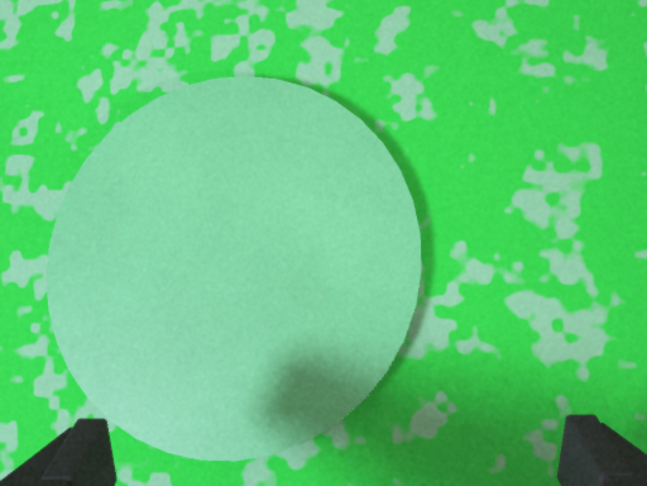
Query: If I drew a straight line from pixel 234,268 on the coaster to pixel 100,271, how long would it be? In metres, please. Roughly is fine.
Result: 0.04
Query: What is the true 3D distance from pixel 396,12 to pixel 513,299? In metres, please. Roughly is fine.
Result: 0.08
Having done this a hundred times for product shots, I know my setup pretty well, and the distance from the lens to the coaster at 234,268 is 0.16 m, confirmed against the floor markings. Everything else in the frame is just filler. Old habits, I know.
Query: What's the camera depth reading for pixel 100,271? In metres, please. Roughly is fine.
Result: 0.17
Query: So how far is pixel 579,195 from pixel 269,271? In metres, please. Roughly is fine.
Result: 0.08
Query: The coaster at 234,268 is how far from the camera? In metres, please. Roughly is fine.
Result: 0.16
